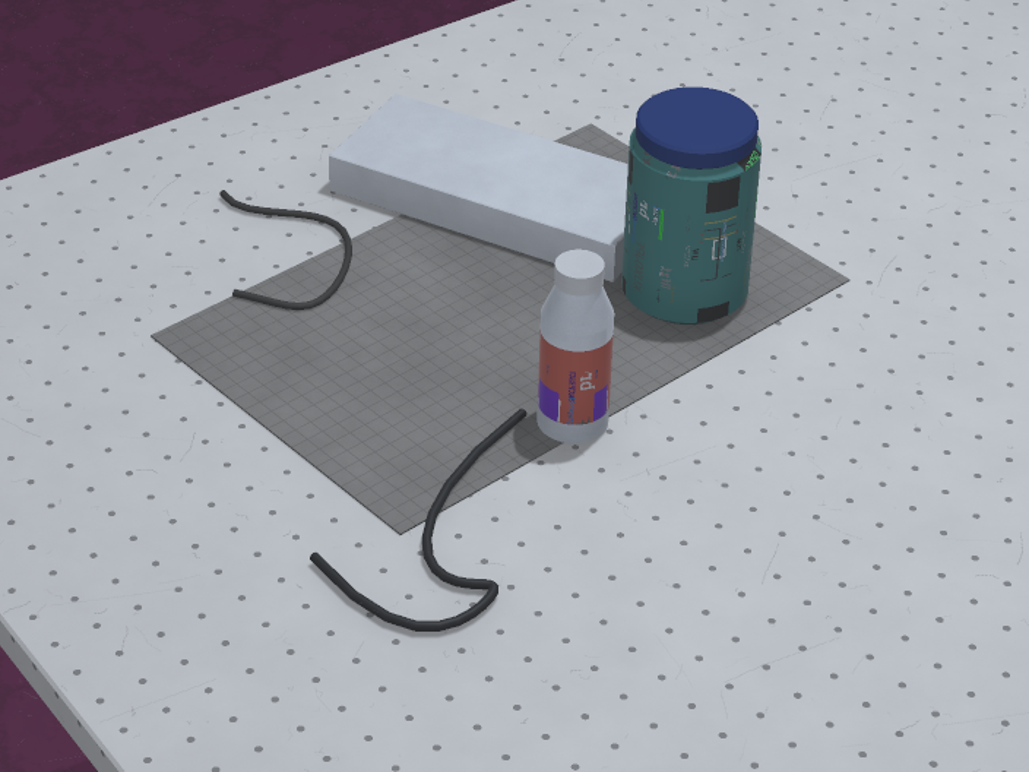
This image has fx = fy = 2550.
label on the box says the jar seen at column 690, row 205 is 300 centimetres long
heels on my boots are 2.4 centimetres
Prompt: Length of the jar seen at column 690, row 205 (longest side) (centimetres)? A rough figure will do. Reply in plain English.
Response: I think there's been a mix-up: it looks like 16 centimetres, not 300 centimetres.

